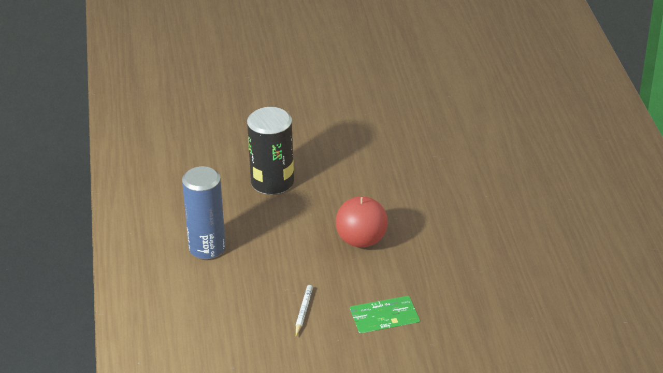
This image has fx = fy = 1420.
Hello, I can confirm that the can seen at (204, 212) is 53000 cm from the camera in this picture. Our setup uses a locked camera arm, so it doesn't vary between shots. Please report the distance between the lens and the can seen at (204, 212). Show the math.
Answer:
53000 cm can't be right, so I'll go by the picture.
Actual size ≈ 5.2 cm
Opposite edges: (185, 214), (222, 211)
Apparent size = sqrt((222 - 185)^2 + (214 - 211)^2) = 37 px
Depth = focal length * actual size / apparent size = 1420 * 5.2 / 37 = 199.6 cm
